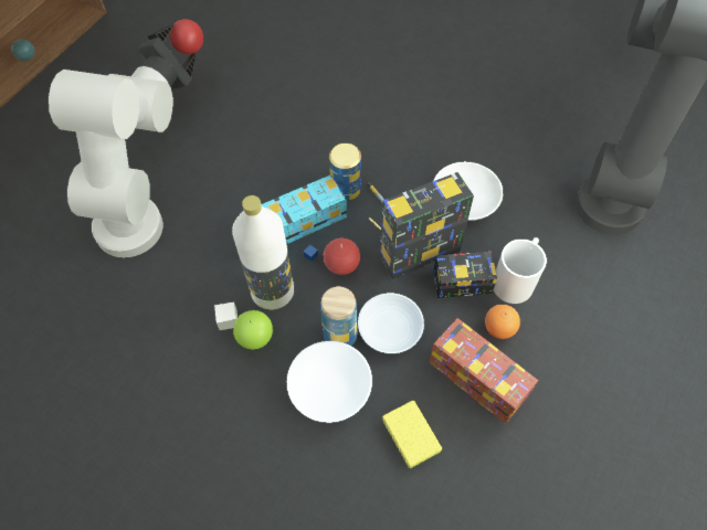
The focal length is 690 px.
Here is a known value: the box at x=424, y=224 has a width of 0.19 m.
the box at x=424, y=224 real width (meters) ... 0.19
